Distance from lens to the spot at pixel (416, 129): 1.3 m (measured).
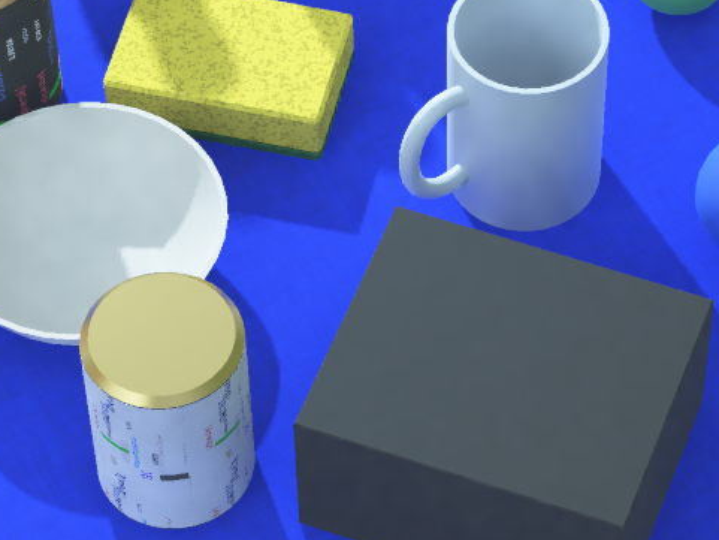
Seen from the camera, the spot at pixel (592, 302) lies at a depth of 1.25 m.
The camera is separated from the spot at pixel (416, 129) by 1.3 m.
